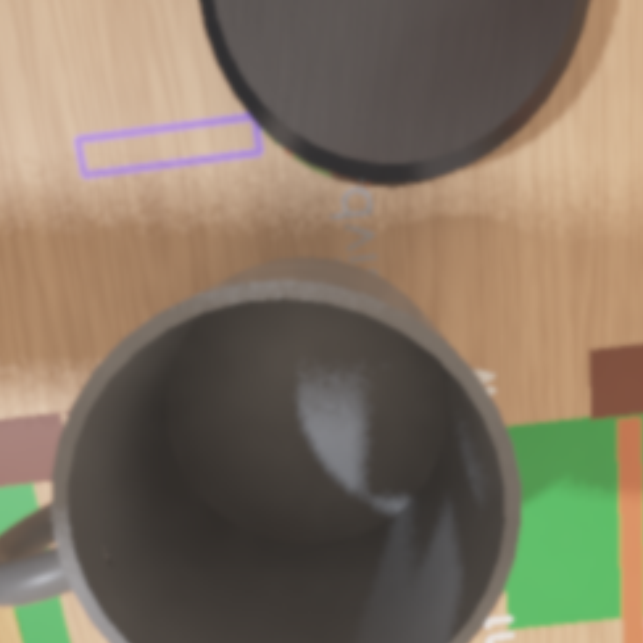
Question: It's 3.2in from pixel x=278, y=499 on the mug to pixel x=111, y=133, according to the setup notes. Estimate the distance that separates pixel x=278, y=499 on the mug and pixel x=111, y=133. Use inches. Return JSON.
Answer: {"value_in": 3.2}

